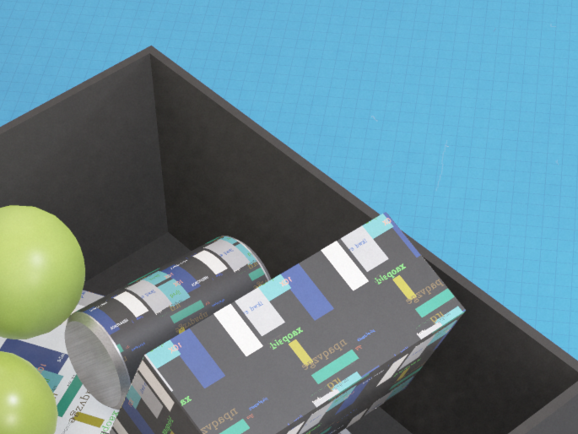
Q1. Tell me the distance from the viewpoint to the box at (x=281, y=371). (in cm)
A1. 93.5 cm.

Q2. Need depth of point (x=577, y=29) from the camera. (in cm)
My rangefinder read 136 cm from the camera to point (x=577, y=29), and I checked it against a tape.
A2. 136 cm.

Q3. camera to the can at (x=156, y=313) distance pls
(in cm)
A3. 98.9 cm.

